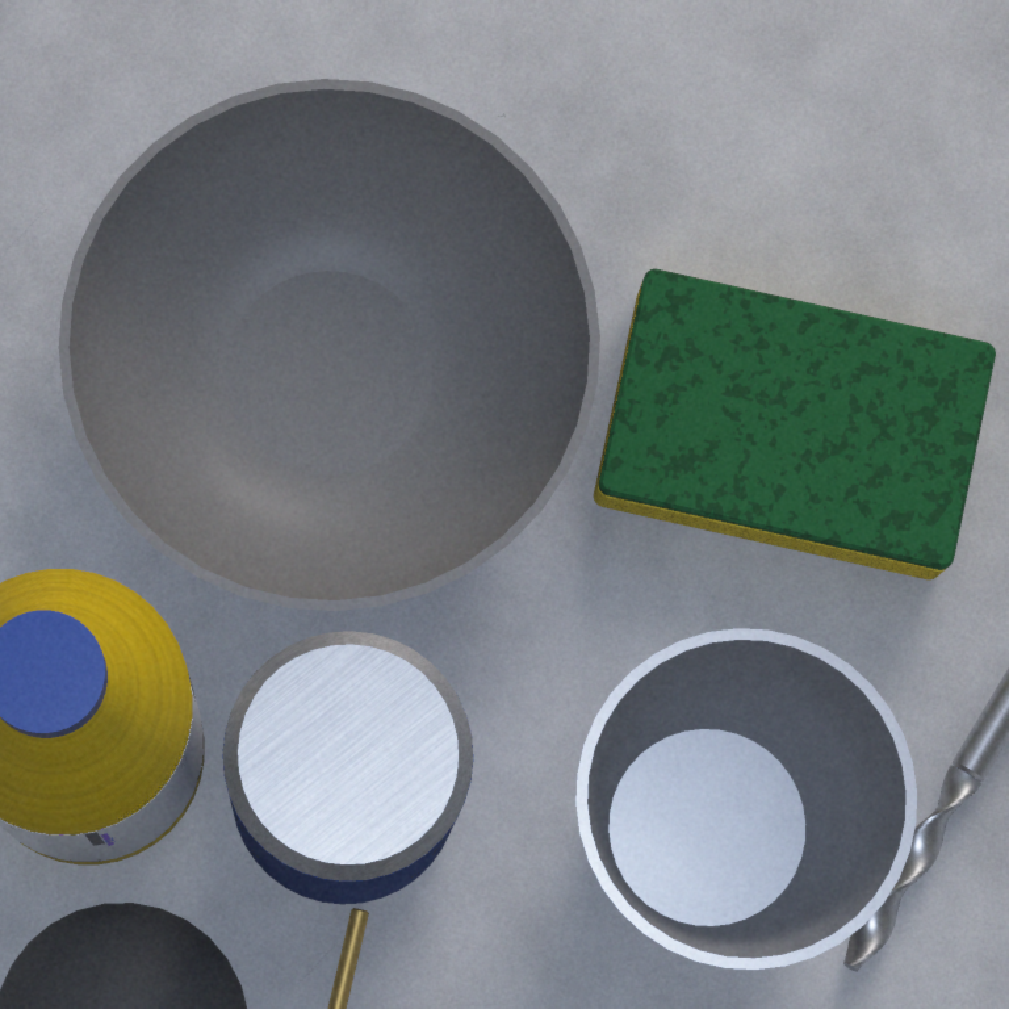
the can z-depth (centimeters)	106
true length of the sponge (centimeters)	10
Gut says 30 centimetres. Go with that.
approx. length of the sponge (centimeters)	10
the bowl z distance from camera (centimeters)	120
